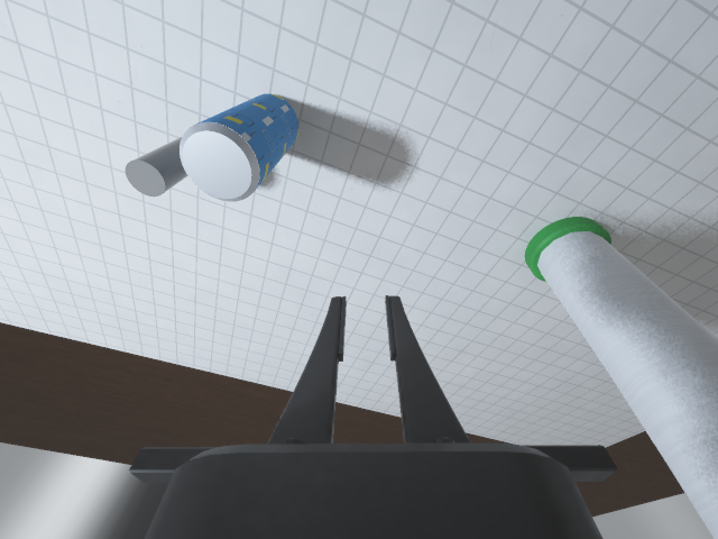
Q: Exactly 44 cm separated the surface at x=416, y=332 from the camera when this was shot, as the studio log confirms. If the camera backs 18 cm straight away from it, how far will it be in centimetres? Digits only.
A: 62
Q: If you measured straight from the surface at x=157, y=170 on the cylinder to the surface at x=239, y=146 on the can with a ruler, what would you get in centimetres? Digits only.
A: 10
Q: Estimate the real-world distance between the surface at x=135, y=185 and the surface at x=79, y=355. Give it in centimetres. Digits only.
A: 229.8
